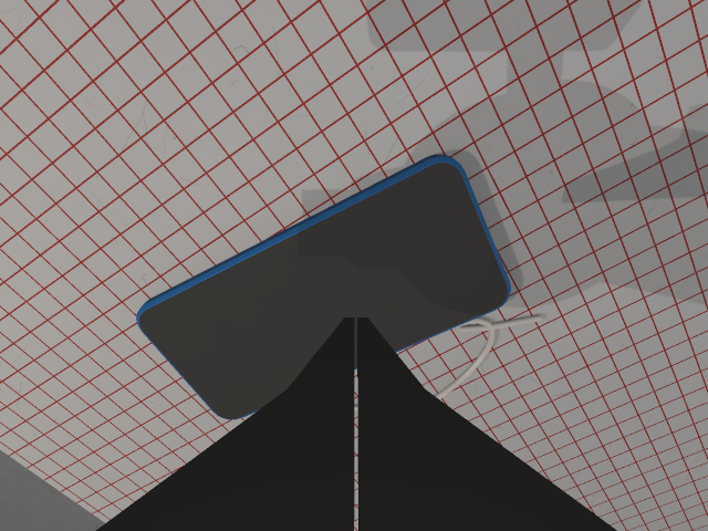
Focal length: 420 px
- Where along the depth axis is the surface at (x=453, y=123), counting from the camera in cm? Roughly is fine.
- 16 centimeters
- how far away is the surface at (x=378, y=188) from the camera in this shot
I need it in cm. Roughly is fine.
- 16 centimeters
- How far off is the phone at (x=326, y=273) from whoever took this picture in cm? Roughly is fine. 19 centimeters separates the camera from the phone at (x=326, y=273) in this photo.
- 19 centimeters
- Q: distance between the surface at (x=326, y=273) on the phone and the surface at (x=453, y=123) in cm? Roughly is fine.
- 8 centimeters
